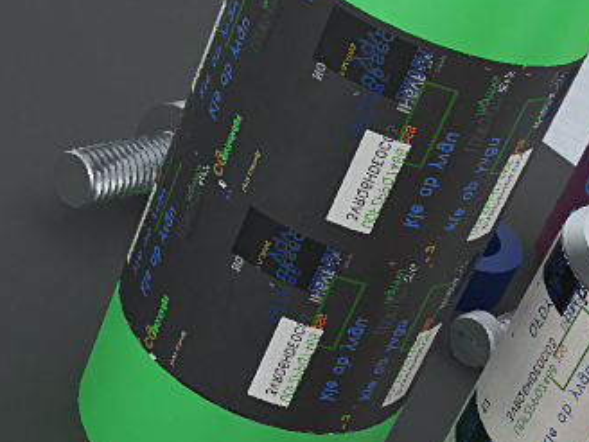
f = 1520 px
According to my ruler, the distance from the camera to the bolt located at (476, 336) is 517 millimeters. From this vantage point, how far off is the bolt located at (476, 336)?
The bolt located at (476, 336) is at a depth of 517 millimeters.
